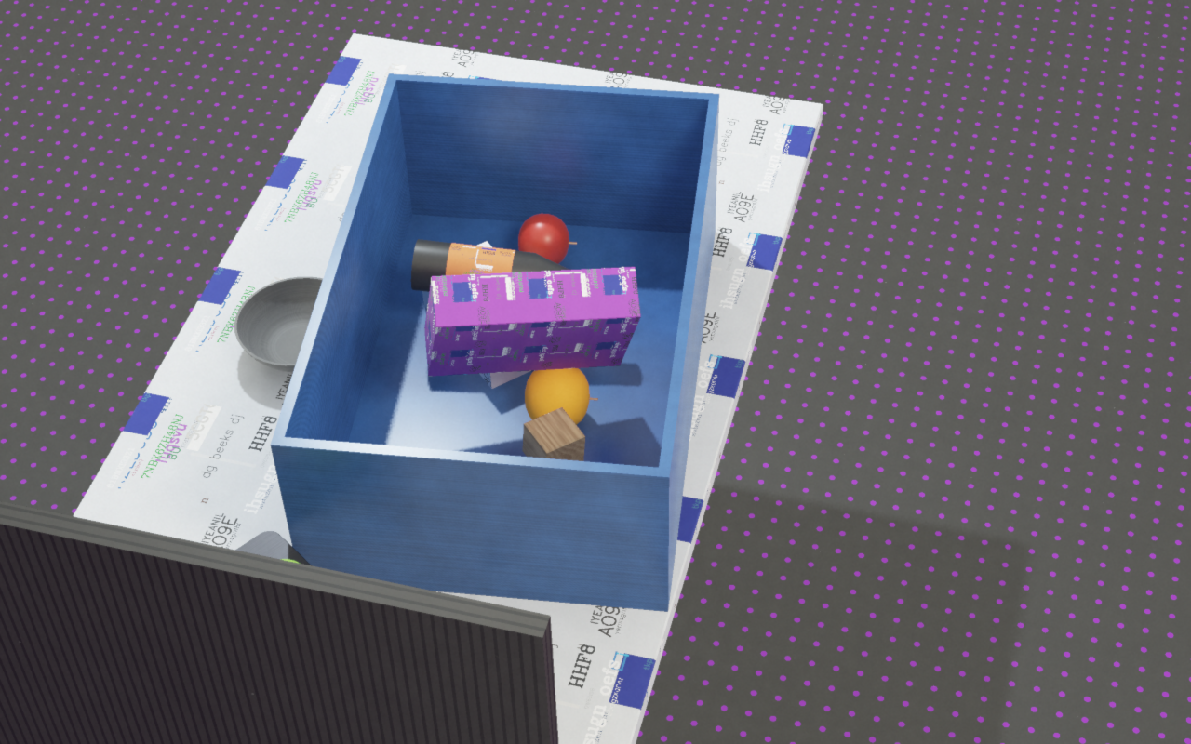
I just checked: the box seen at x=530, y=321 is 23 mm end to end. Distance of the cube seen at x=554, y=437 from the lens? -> 209 centimeters
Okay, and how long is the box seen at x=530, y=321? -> About 23 centimeters, going by the photo. Is 23 mm a typo?
